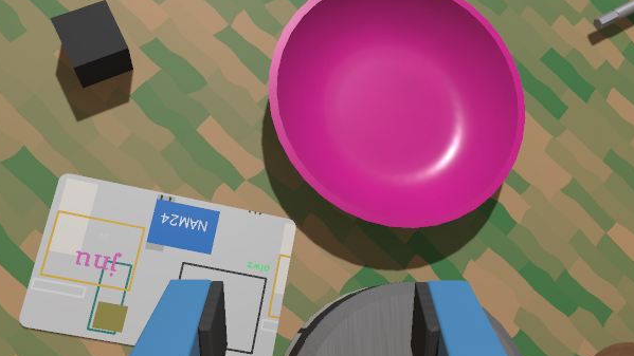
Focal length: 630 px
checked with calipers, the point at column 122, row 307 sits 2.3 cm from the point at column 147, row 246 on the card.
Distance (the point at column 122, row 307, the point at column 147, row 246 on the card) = 2.3 cm
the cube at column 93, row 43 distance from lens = 22.1 cm
